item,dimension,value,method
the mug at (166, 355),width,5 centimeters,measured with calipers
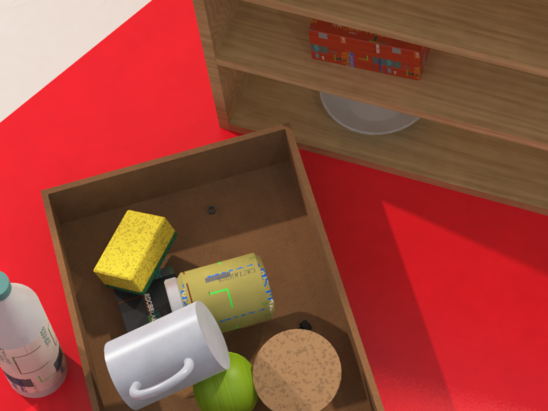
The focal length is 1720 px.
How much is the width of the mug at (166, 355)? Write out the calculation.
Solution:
Real size = 5.0 cm (given)
There's nothing to calculate: the width is 5.0 cm.
